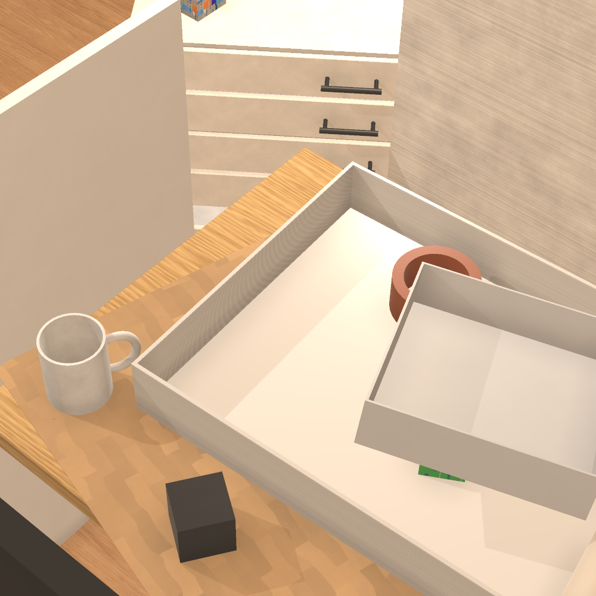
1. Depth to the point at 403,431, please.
Estimated at 1.24 m.
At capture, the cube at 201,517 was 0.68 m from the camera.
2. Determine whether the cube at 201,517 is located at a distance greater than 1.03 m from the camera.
no
